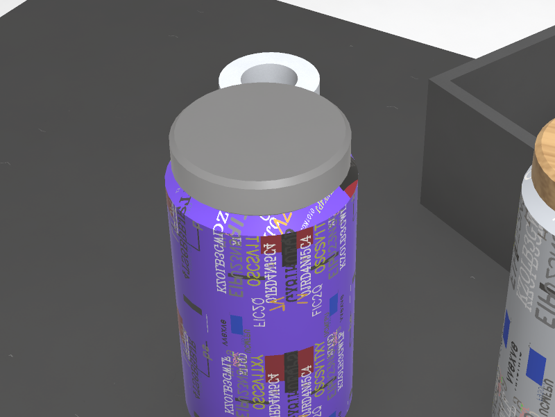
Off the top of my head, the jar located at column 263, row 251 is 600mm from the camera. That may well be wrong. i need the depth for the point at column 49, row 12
788mm

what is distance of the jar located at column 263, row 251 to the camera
427mm

